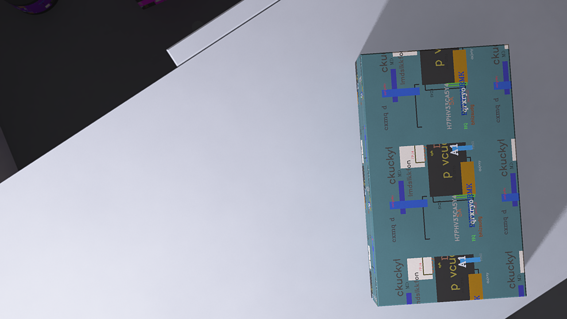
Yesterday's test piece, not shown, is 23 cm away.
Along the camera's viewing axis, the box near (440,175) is 84 cm out.
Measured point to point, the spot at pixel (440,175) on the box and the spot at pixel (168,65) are 72 cm apart.
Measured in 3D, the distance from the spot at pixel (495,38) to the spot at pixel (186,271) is 27 cm.
